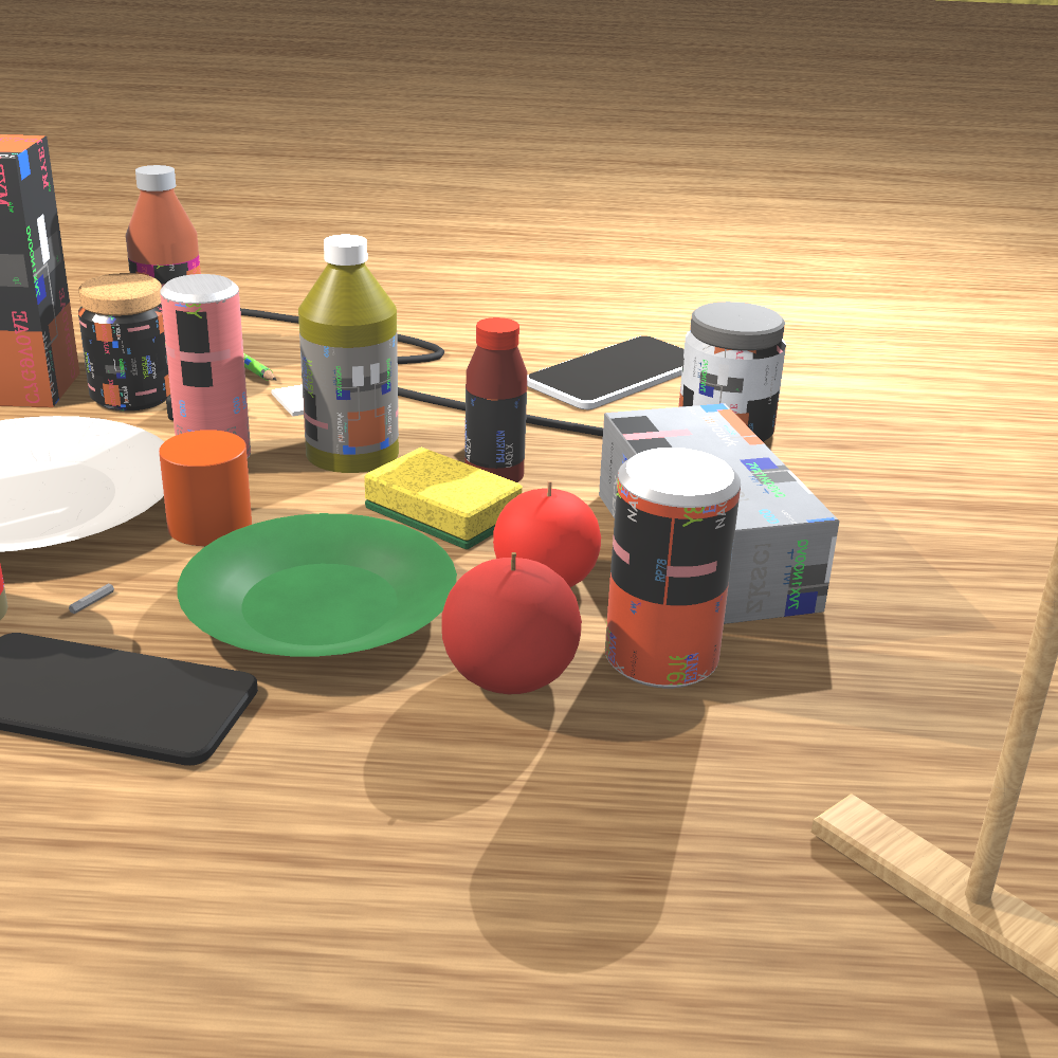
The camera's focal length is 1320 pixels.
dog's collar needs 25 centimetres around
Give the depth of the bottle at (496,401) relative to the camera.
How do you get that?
Actual span ≈ 4.2 cm
Edge pixels: (466, 398), (526, 400)
Span in the image = √((526 - 466)² + (400 - 398)²) = 60 px
Depth = focal length × actual span / span in the image = 1320 × 4.2 / 60 = 92.4 cm
